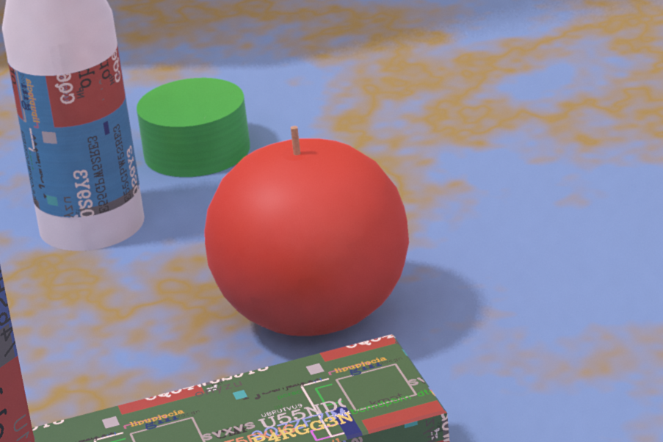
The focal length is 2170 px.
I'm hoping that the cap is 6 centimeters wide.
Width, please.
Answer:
Approximately 4 centimeters.
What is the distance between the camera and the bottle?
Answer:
Approximately 81 centimeters.
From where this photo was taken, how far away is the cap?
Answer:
Approximately 88 centimeters.
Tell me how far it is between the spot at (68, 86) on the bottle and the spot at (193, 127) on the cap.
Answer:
Approximately 8 centimeters.
